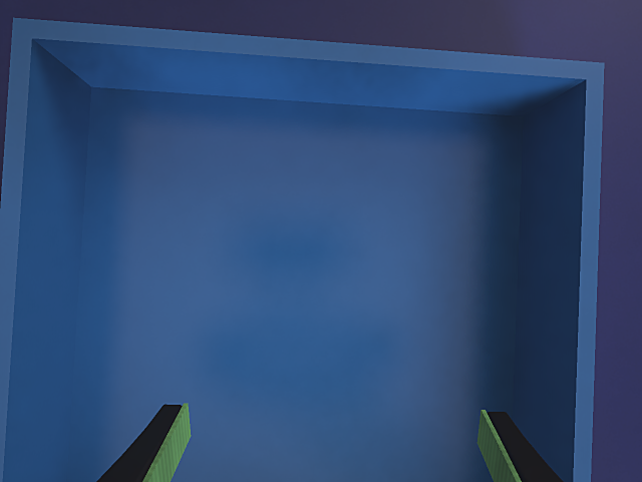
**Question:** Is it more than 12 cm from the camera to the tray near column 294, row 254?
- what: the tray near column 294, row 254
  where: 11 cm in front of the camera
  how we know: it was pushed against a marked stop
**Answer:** No

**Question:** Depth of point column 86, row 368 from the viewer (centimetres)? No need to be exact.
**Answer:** 11 cm

